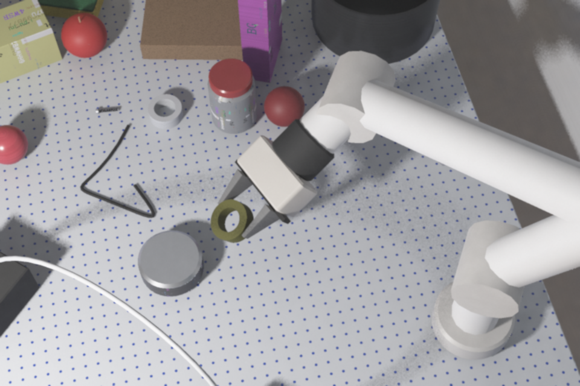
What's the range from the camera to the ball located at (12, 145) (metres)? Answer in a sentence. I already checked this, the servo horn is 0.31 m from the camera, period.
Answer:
The camera depth at the ball located at (12, 145) is 1.32 m.
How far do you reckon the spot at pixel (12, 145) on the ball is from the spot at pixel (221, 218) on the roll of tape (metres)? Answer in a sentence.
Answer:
As the crow flies, the spot at pixel (12, 145) on the ball to the spot at pixel (221, 218) on the roll of tape is 0.33 m.
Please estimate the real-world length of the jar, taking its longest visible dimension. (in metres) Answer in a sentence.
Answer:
The overall length of the jar works out to 0.11 m.
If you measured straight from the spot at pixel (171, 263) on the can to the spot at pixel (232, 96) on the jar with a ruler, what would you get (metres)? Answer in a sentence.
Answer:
In the real scene, the spot at pixel (171, 263) on the can and the spot at pixel (232, 96) on the jar are separated by 0.25 m, point to point.
